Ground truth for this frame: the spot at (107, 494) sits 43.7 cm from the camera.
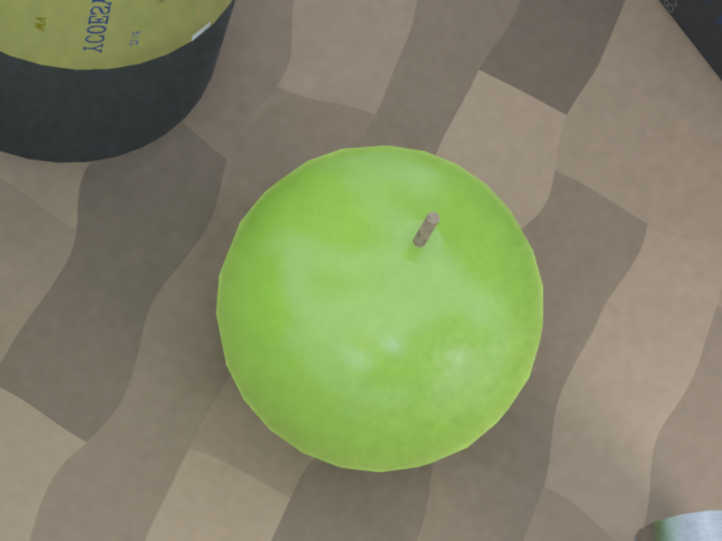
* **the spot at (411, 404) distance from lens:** 40.3 cm
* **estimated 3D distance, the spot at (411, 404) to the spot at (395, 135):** 11.9 cm
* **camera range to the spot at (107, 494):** 43.7 cm
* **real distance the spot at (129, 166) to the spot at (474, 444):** 11.6 cm
